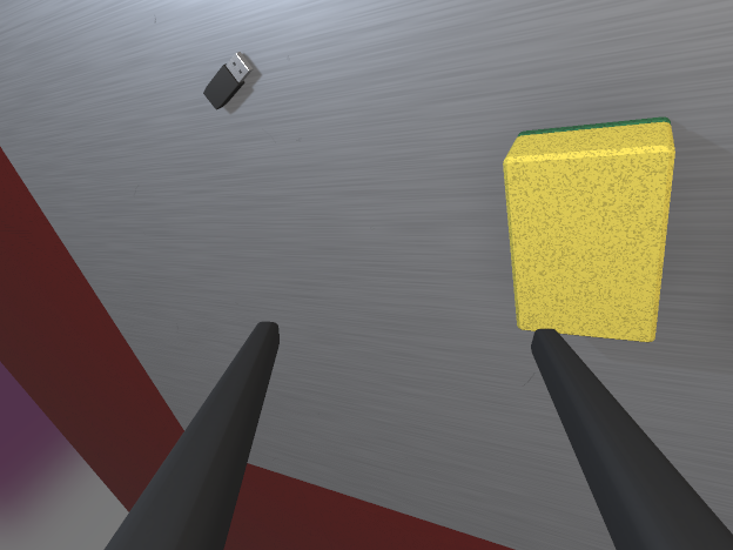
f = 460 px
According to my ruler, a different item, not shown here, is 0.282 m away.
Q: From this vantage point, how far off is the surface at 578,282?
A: ~0.221 m
